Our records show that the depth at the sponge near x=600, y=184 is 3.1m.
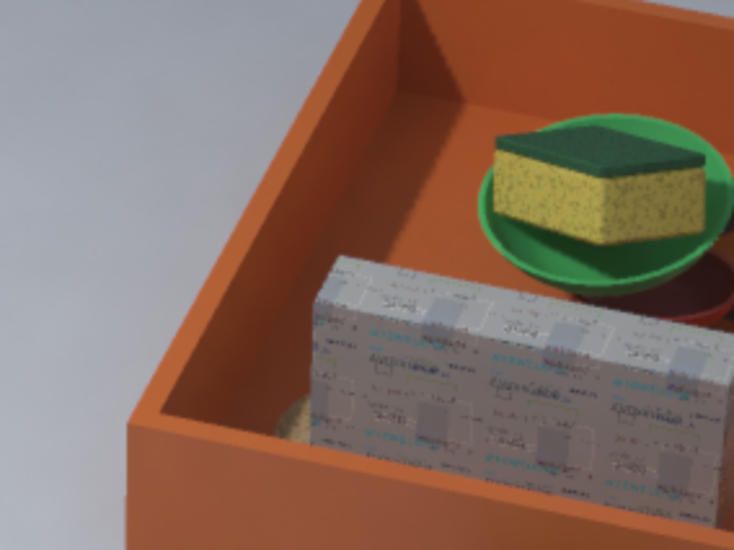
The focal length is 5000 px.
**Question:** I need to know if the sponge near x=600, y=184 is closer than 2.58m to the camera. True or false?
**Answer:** False.

